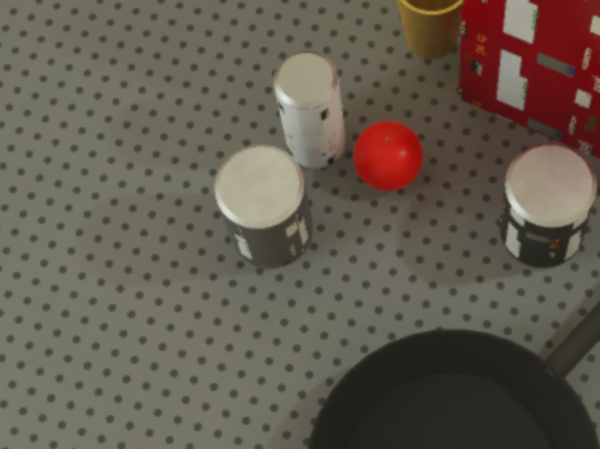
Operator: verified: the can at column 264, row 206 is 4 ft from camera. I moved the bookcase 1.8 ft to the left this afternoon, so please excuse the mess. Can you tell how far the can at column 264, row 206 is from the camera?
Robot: 4 ft.
